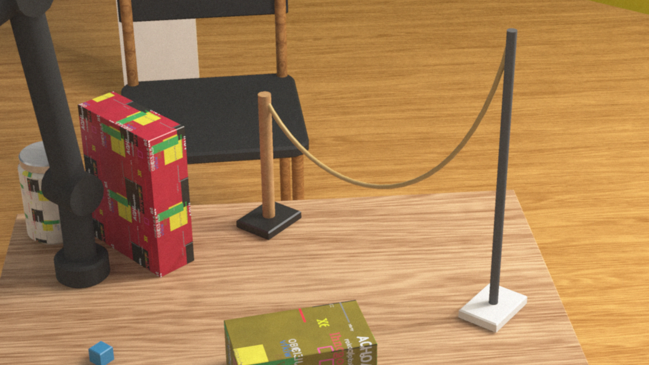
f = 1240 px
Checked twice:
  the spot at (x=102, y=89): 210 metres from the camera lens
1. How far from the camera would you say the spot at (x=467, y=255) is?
It's roughly 1.82 metres from the lens.
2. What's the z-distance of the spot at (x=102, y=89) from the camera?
About 4.21 metres, going by the photo. Is 210 metres a typo?
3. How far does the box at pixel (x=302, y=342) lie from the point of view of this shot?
Approximately 1.53 metres.
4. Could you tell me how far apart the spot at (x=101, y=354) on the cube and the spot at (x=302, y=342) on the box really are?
It's about 0.27 metres.
